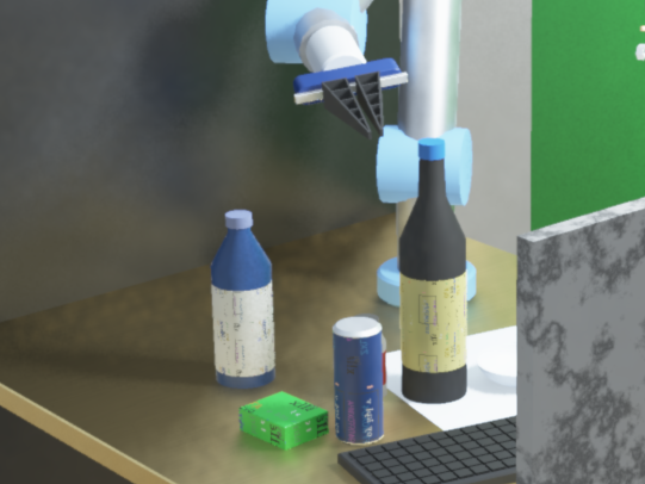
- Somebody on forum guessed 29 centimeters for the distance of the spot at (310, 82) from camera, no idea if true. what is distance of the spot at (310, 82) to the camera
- 252 centimeters from the camera.
